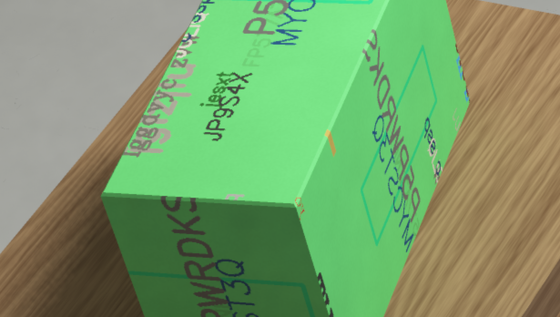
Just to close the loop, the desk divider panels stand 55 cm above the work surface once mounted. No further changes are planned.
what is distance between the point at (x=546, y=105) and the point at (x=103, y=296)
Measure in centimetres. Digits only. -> 15.3
